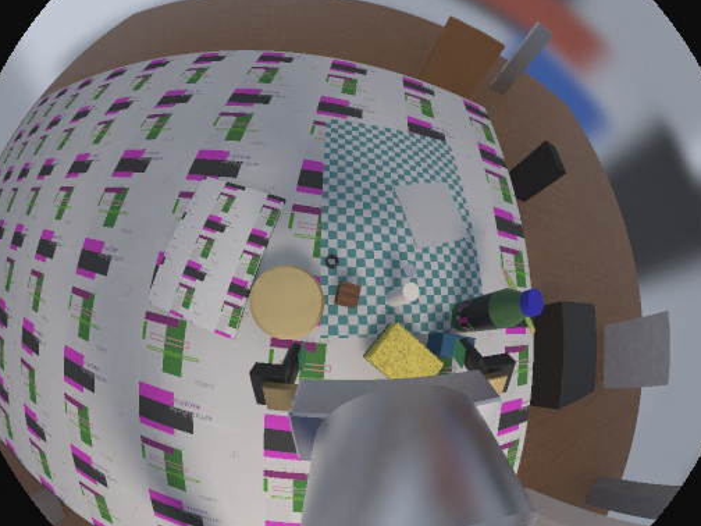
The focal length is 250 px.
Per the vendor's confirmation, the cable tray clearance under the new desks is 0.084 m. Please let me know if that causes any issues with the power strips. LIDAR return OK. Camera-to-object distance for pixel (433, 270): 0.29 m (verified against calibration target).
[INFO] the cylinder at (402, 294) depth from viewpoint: 0.224 m
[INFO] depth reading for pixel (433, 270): 0.29 m
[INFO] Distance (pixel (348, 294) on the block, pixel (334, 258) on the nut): 0.046 m
